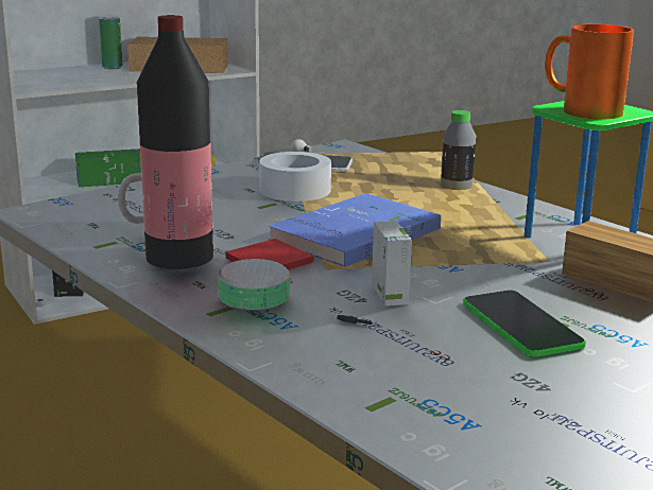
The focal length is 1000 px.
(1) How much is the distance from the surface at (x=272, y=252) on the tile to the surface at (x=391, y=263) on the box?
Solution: About 8.3 inches, straight-line.
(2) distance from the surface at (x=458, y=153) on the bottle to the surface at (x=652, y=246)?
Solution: Estimated: 17.4 inches.
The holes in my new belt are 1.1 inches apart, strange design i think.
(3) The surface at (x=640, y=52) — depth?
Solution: About 178.7 inches.
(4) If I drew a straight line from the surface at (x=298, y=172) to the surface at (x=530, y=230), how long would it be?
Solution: About 14.3 inches.
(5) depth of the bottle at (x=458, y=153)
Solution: 62.2 inches.
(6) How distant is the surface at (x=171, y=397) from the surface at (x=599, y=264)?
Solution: Roughly 47.1 inches.
